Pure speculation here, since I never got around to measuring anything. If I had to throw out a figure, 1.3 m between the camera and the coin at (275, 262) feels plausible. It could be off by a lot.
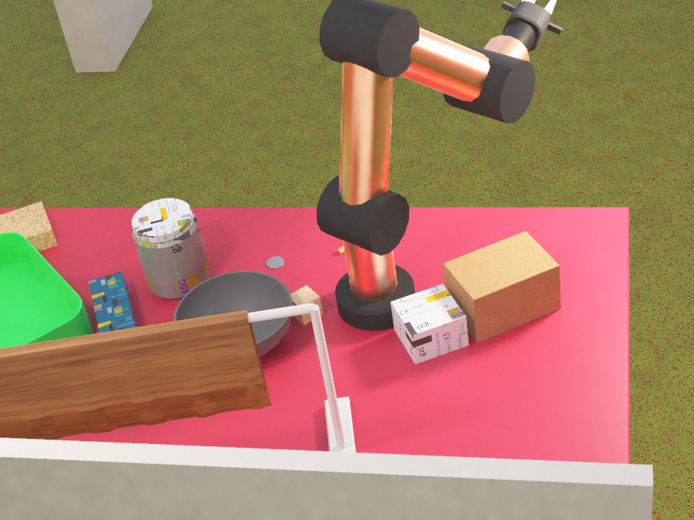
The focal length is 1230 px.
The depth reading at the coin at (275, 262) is 1.7 m.
